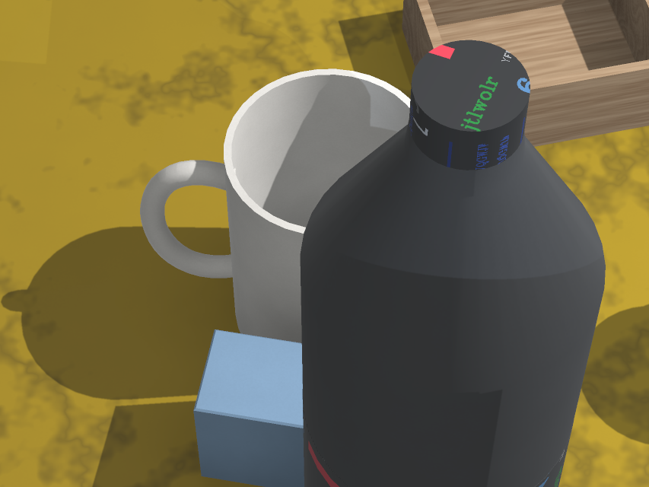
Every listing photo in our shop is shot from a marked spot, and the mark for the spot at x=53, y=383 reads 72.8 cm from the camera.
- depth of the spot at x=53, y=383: 72.8 cm
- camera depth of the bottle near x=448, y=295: 45.7 cm
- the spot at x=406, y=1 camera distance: 81.5 cm
